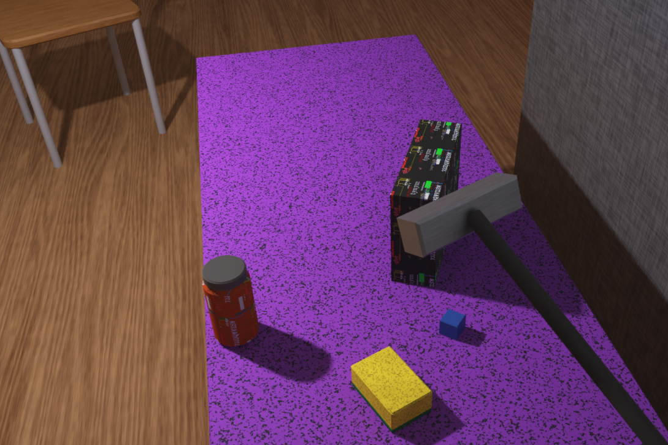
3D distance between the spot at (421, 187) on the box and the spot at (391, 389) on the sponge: 28 cm.
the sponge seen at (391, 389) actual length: 10 cm.
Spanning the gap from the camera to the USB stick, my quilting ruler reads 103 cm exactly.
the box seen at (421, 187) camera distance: 96 cm.
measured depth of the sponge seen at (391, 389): 85 cm.
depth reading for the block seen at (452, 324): 94 cm.
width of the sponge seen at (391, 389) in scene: 7 cm.
